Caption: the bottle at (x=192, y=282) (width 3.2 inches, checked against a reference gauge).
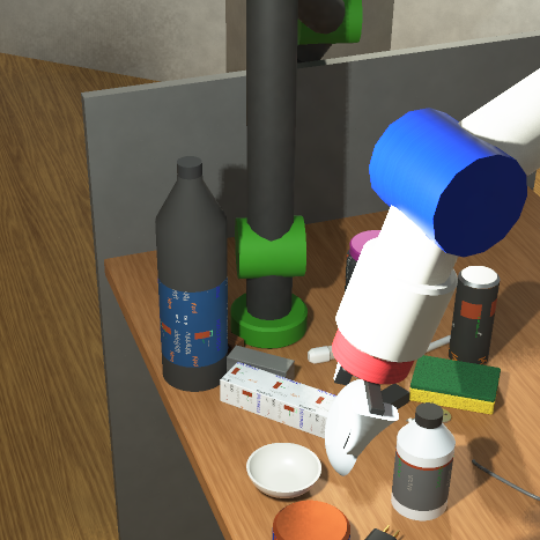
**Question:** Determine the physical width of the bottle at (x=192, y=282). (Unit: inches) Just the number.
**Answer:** 3.2

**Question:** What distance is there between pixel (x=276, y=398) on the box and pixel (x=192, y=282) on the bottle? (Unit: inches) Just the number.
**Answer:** 6.7

